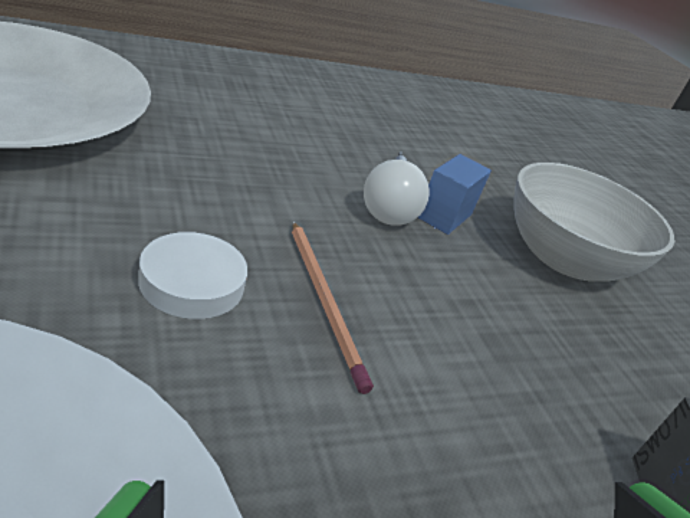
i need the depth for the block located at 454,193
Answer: 41.2 cm
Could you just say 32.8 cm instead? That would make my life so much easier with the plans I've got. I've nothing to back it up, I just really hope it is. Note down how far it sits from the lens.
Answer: 41.2 cm
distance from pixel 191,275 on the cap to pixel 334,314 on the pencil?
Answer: 7.4 cm
